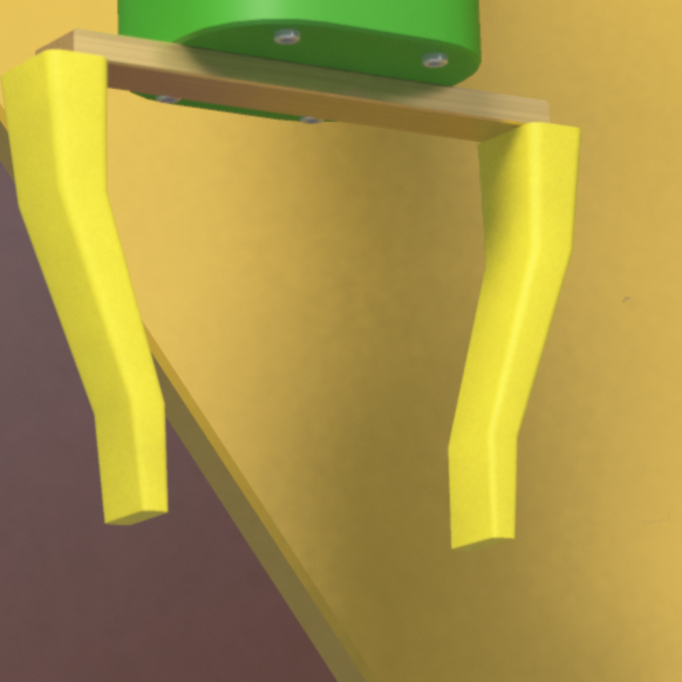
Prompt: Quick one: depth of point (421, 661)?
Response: 89.1 centimeters.

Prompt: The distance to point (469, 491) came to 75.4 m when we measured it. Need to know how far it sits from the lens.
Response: 75.4 m can't be right. It looks like about 75.4 centimeters.

